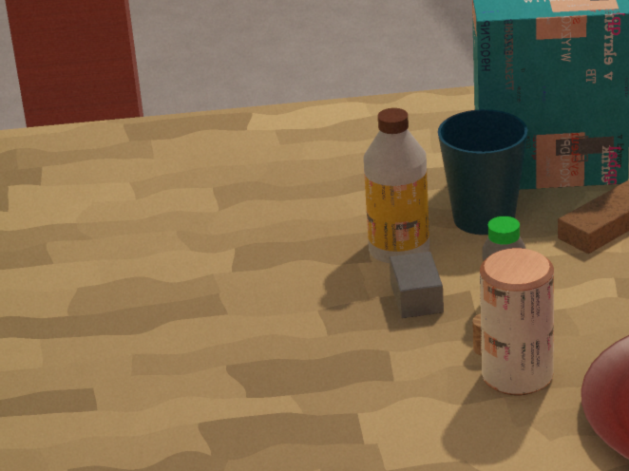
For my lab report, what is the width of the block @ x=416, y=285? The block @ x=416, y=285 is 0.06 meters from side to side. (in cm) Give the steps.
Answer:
Actual size: about 6.0 cm (as stated)
Answer: 6.0 cm
